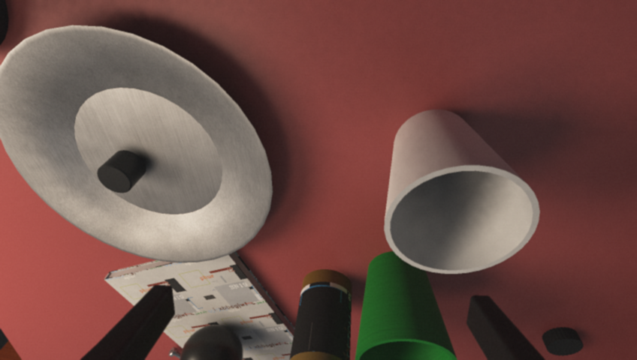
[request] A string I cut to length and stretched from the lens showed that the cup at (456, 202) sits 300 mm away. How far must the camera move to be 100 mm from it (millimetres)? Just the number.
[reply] 200
